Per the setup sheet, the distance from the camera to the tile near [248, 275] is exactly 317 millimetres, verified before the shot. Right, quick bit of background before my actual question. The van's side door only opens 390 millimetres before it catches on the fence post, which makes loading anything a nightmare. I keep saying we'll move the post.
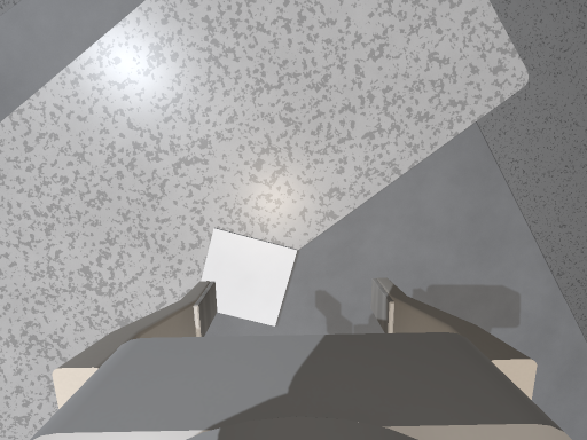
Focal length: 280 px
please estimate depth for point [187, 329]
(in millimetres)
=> 139 millimetres.
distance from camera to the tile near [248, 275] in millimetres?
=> 317 millimetres.
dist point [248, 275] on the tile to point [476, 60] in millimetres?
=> 333 millimetres.
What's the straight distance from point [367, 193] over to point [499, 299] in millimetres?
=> 209 millimetres.
